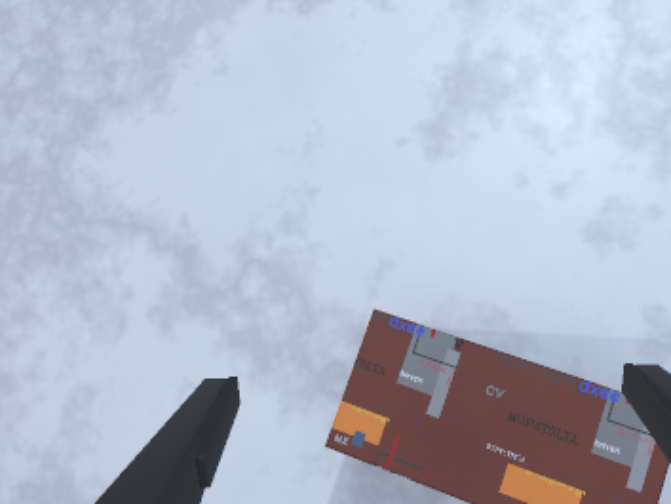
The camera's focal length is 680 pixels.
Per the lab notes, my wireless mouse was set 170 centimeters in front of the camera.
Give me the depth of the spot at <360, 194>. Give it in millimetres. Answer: Around 287 millimeters.
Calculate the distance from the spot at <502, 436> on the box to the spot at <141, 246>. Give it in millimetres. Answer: Around 180 millimeters.
